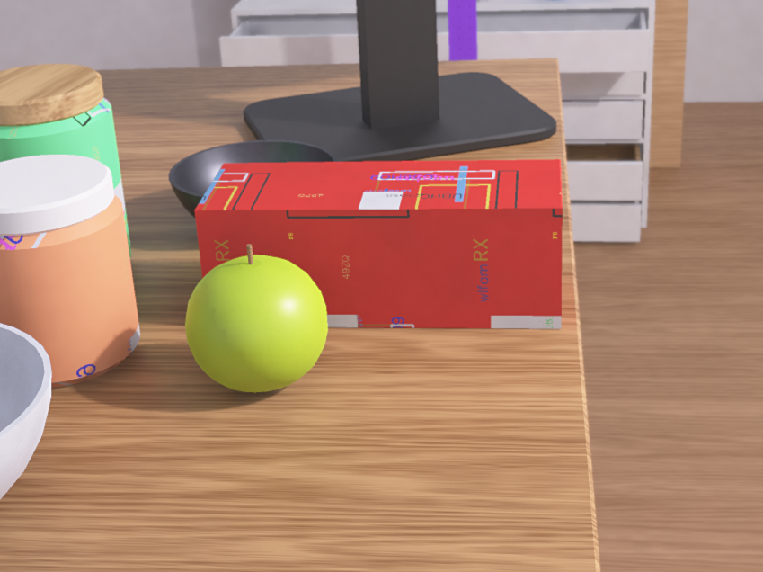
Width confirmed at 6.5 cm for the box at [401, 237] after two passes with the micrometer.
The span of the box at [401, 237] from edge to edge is 6.5 cm.
